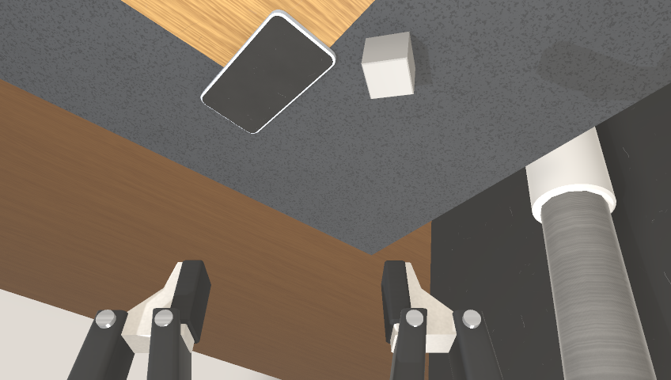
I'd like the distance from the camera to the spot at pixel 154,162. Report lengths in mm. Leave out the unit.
2121
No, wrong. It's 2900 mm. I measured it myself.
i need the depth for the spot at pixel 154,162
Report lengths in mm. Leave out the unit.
2900
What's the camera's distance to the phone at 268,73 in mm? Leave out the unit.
630
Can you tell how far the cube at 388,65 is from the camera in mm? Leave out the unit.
540
